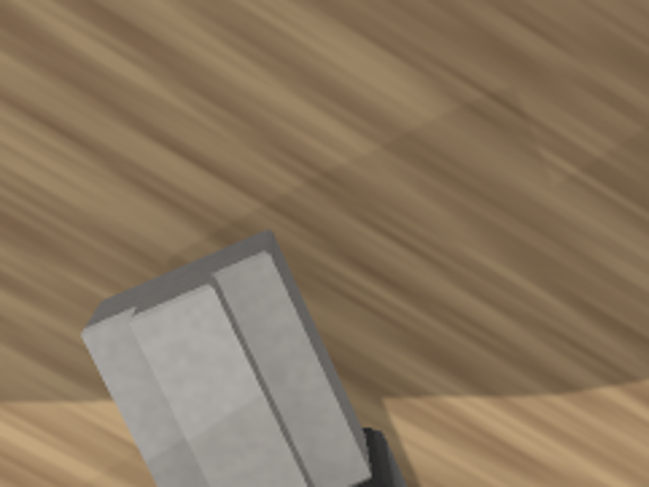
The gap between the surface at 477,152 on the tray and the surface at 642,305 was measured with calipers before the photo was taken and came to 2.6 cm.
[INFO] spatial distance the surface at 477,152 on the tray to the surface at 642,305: 2.6 cm
